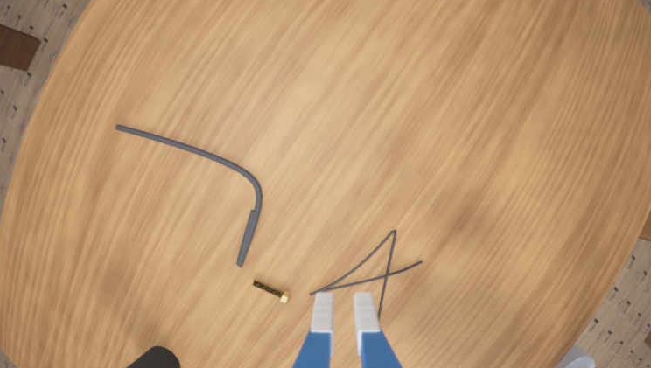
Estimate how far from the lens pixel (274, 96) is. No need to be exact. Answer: roughly 33 centimeters
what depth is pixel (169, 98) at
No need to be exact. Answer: roughly 34 centimeters
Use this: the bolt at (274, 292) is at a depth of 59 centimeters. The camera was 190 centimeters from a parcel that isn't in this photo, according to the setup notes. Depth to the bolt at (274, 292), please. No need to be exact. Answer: 59 centimeters
